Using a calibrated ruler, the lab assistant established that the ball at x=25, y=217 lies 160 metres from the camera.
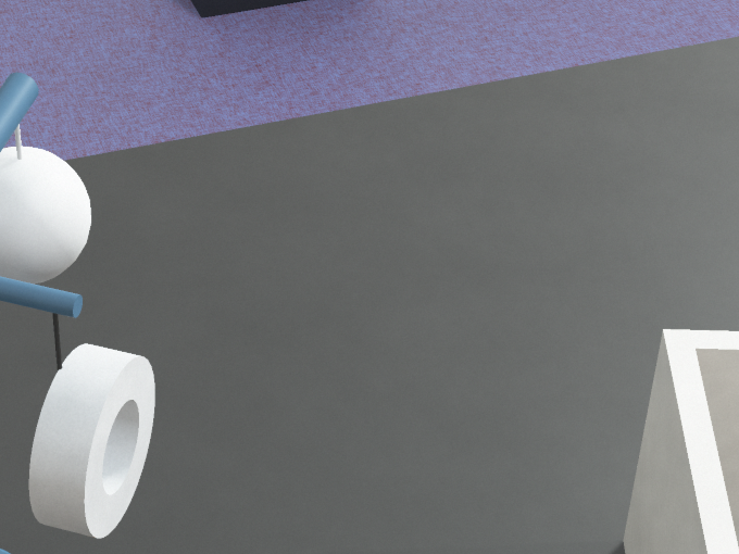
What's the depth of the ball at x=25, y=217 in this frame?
I think there's been a mix-up: it looks like 0.732 metres, not 160 metres.
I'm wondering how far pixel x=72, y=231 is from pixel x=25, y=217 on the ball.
0.022 metres
